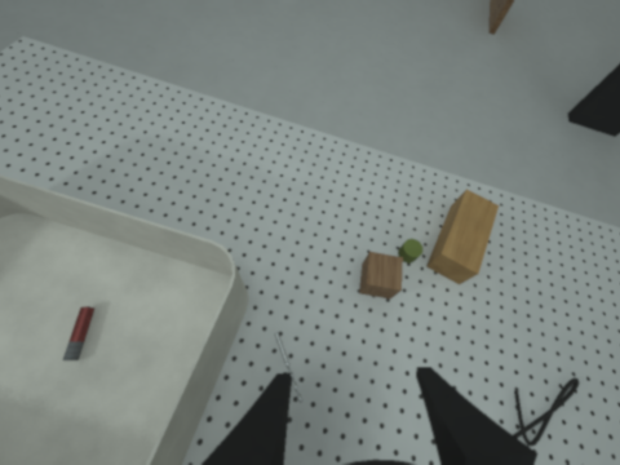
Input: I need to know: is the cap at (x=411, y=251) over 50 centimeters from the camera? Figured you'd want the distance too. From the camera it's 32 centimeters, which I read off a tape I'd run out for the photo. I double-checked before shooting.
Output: Nope.
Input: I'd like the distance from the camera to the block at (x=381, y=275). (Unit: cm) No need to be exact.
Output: 29 centimeters.
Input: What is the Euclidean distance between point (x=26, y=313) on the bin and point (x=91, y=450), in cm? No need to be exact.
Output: 13 centimeters.
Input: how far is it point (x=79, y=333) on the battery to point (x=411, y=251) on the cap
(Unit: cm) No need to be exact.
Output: 32 centimeters.
